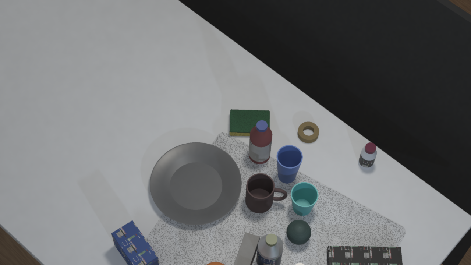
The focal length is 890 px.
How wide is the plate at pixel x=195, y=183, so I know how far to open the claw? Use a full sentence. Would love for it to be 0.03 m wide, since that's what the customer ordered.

The true width of the plate at pixel x=195, y=183 is 0.25 m.

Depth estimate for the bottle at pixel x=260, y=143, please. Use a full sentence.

The bottle at pixel x=260, y=143 is at a depth of 2.4 m.

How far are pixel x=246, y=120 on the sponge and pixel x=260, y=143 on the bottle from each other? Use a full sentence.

The direct distance between pixel x=246, y=120 on the sponge and pixel x=260, y=143 on the bottle works out to 0.16 m.

